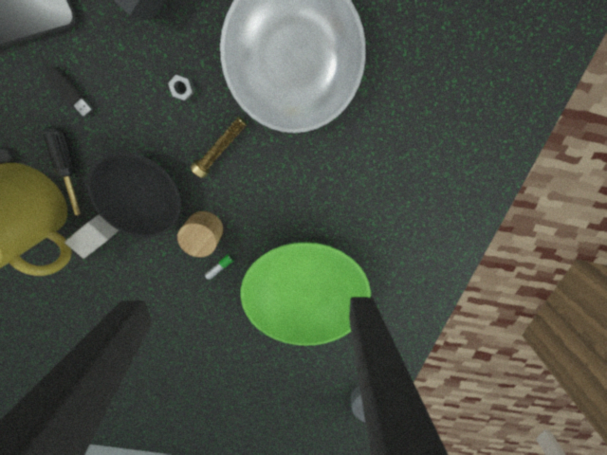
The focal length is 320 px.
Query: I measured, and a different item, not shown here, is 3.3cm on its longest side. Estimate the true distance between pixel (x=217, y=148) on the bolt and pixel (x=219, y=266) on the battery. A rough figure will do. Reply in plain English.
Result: A straight line from pixel (x=217, y=148) on the bolt to pixel (x=219, y=266) on the battery would be 15cm long.
